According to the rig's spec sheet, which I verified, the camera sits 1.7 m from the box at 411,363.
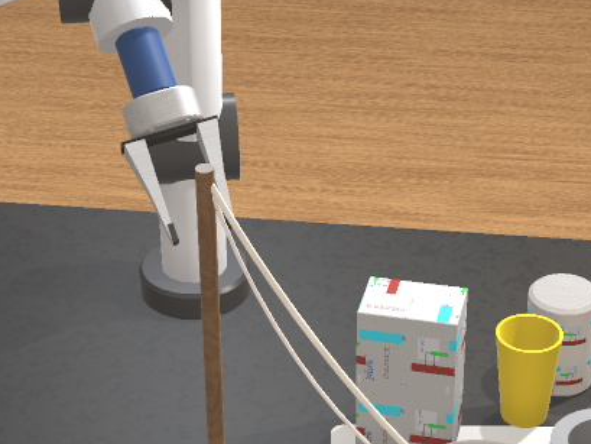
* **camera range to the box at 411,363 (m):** 1.7
